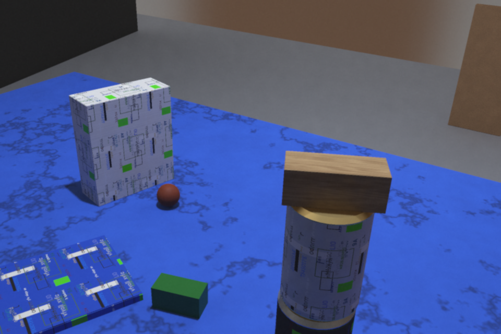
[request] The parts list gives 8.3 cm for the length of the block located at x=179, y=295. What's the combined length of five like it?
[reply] 41.5 cm
